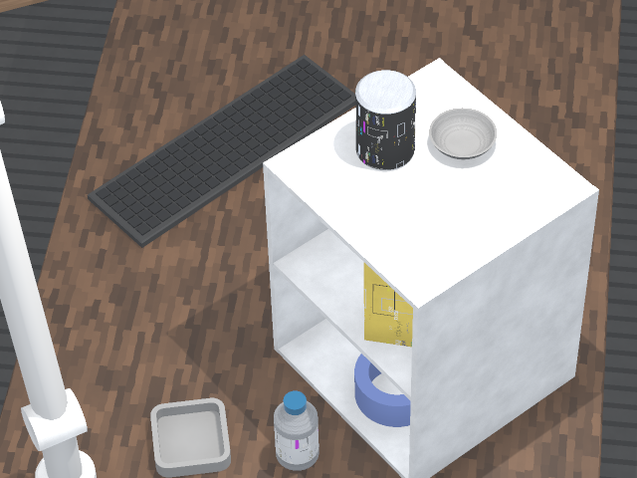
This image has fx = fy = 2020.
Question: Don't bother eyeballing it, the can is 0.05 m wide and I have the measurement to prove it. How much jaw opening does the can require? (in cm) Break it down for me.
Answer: Actual size ≈ 5.0 cm (from the question)
No estimate is needed, so the answer is 5.0 cm.
